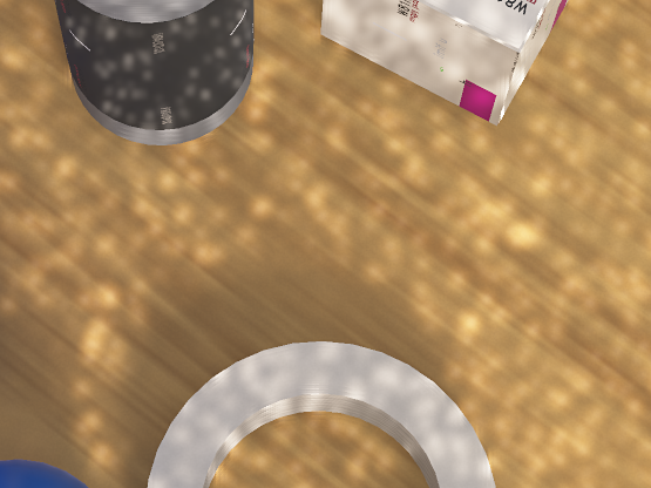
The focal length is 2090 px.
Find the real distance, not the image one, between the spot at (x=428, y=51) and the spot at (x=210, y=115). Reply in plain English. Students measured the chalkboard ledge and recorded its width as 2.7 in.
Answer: Straight-line distance, the spot at (x=428, y=51) to the spot at (x=210, y=115): 3 in.
